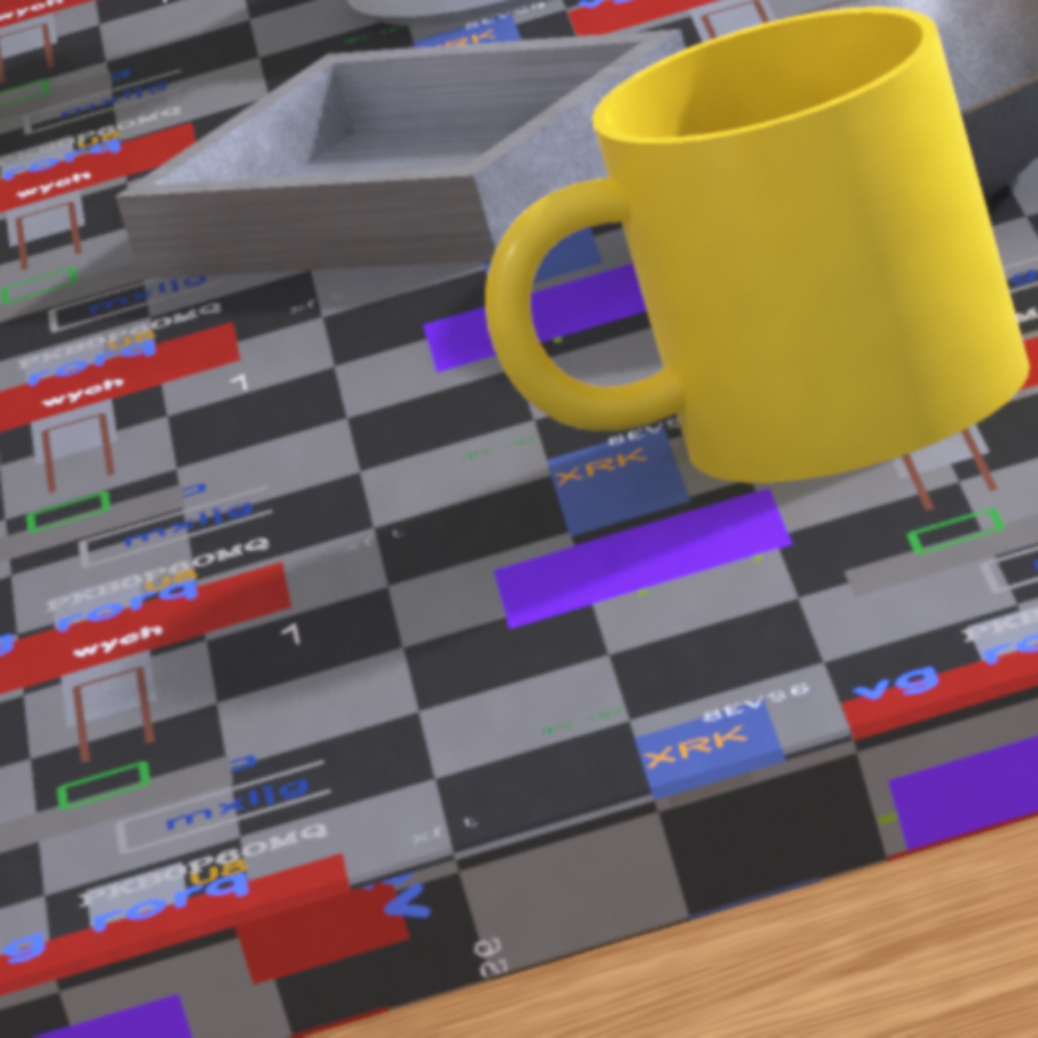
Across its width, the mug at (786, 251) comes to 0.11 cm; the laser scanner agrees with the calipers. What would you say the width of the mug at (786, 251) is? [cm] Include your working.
0.11 cm can't be right, so I'll go by the picture.
Depth ≈ 177.6 cm
Edges: (489, 334), (982, 199)
Size in the image = √((982 - 489)² + (334 - 199)²) = 511 px
Focal length ≈ 8100 px
Real size = depth · size in the image / focal length = 177.6 · 511 / 8100 = 11.2 cm
